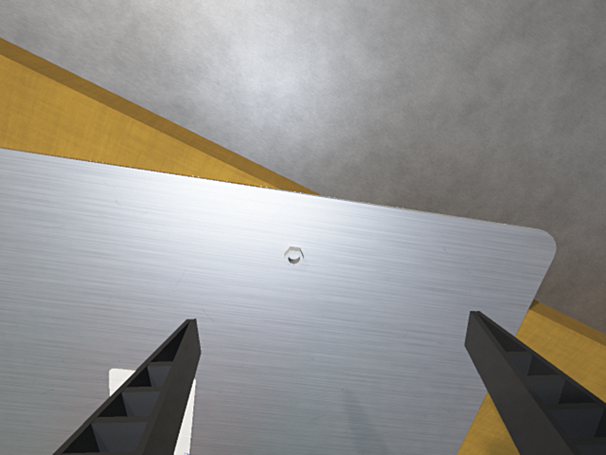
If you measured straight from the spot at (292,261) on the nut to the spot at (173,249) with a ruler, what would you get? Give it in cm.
7

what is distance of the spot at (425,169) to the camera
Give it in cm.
92

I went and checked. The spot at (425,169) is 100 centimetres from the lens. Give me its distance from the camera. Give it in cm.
100

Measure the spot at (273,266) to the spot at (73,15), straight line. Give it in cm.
85

